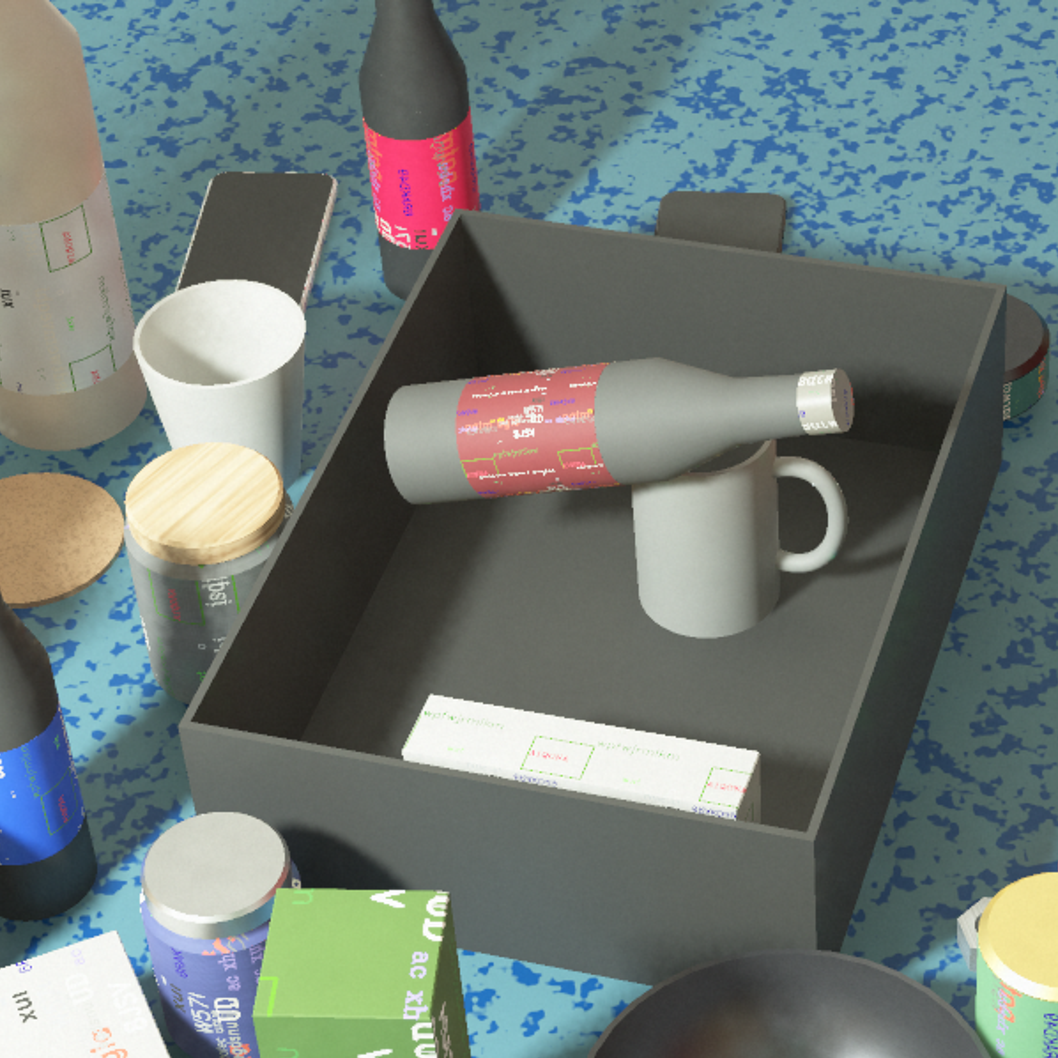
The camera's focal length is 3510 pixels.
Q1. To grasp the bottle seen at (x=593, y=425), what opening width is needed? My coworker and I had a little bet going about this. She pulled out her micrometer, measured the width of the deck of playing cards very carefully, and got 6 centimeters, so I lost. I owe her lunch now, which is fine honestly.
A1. 6 centimeters

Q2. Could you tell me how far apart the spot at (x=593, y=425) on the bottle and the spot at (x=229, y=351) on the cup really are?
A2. 30 centimeters

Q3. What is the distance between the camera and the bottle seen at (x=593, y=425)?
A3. 169 centimeters

